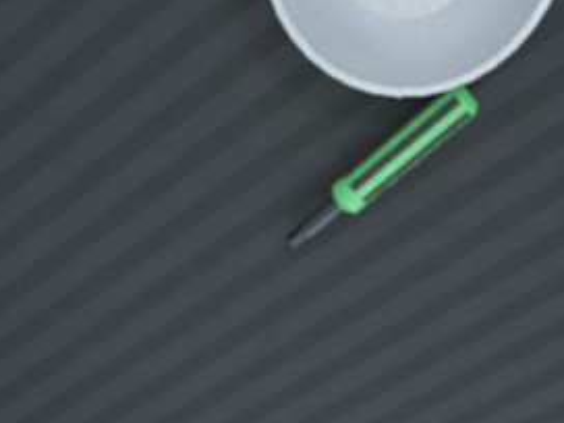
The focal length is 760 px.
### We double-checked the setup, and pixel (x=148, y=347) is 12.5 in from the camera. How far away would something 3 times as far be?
37.5 in

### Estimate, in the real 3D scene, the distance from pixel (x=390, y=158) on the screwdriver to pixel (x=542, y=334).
3.9 in

